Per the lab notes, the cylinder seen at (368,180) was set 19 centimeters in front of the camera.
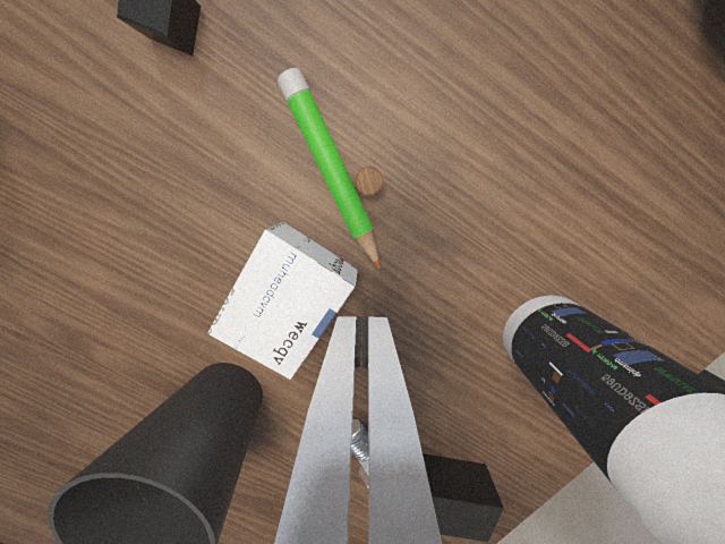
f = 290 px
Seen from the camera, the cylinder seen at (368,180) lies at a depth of 19 centimeters.
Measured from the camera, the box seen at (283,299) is 19.7 centimeters away.
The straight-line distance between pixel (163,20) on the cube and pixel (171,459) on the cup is 24.4 centimeters.
